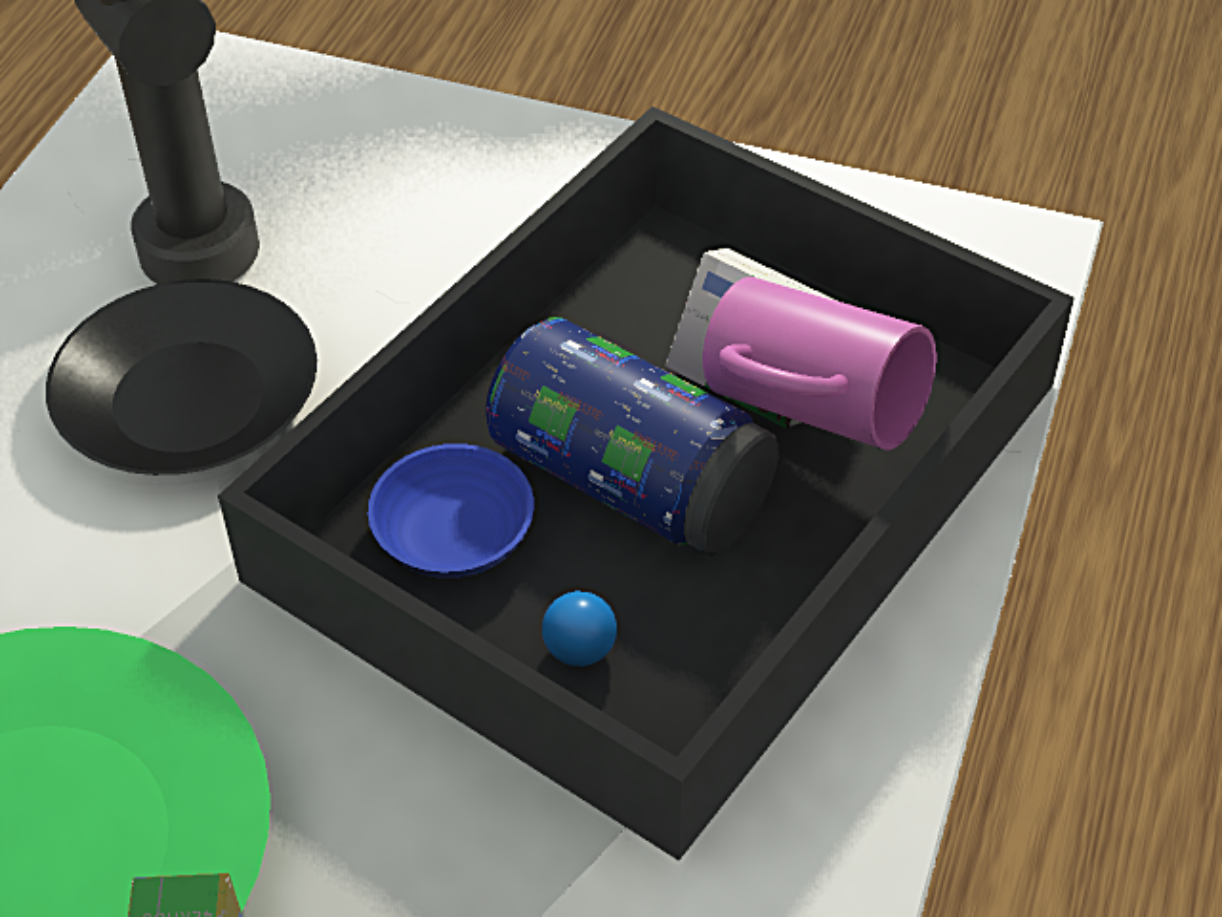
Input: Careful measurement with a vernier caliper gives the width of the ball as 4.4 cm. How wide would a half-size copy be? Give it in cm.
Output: 2.2 cm
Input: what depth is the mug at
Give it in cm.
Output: Approx. 117.7 cm
